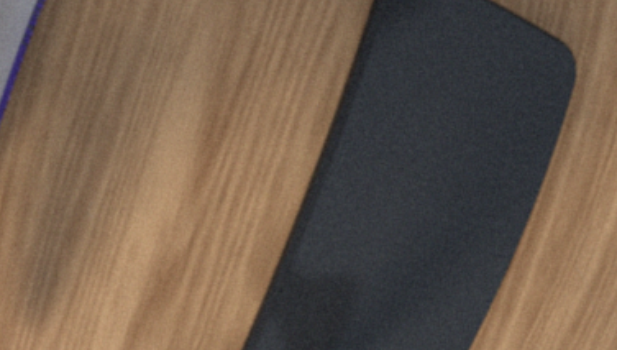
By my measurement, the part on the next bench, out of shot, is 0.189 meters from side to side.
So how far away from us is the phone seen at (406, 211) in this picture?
0.149 meters
